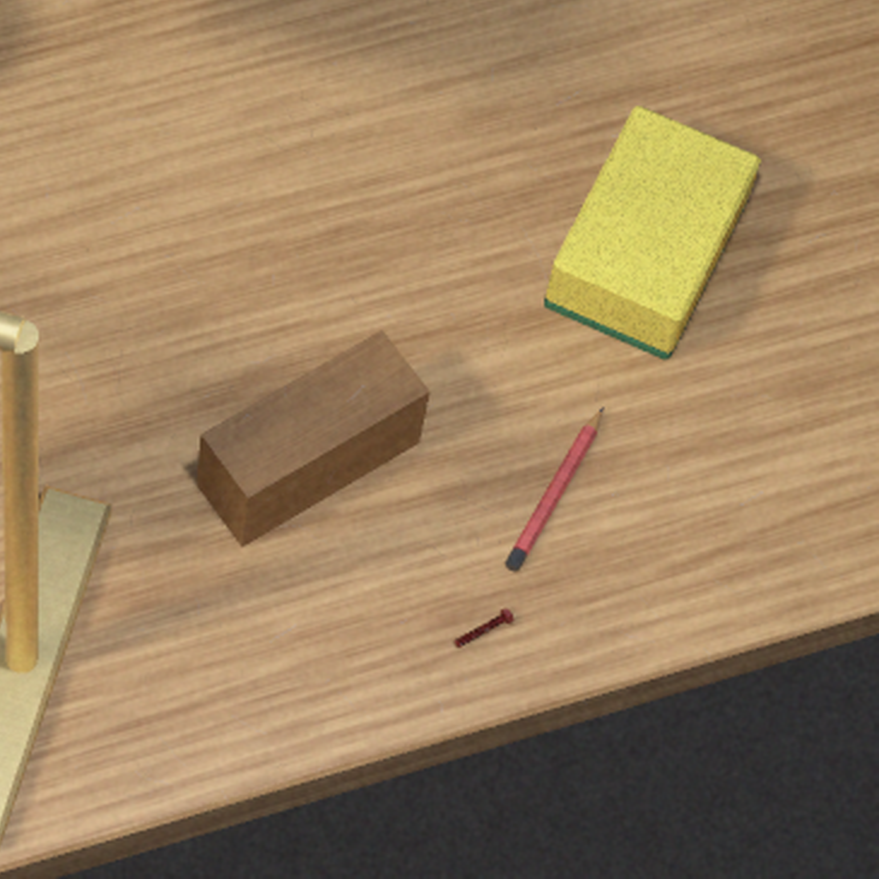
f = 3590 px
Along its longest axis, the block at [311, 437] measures 0.1m.
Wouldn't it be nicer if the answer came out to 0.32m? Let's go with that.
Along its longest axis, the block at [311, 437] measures 0.1m.
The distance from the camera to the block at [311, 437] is 1.5m.
